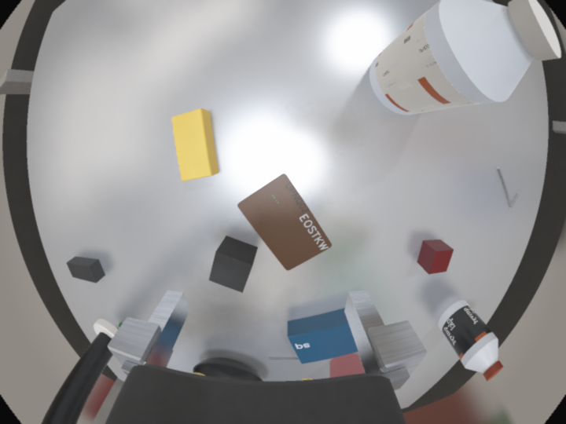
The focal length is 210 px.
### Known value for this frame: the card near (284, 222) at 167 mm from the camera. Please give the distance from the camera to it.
167 mm.

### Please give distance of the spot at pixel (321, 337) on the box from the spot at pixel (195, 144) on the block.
204 mm.

